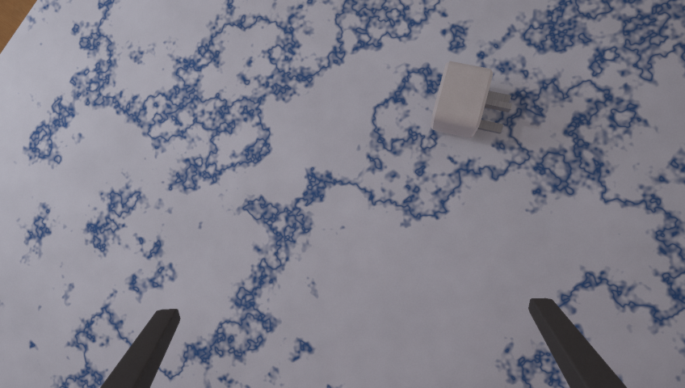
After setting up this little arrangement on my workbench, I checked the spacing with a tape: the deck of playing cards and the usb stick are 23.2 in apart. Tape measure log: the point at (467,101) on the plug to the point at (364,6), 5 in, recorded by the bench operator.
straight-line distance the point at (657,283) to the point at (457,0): 9.9 in
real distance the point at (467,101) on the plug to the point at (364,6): 5 in
